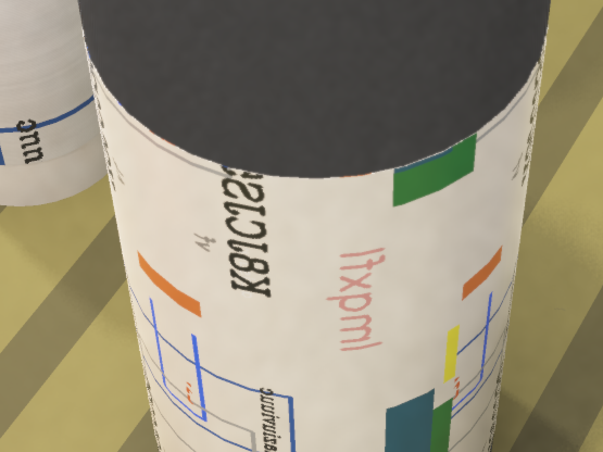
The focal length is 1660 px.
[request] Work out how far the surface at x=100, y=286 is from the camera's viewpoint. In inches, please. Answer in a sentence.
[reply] The distance between the lens and the surface at x=100, y=286 is 15 inches.
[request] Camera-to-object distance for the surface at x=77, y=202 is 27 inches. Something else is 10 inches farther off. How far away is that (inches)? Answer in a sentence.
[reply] That comes to 37 inches.
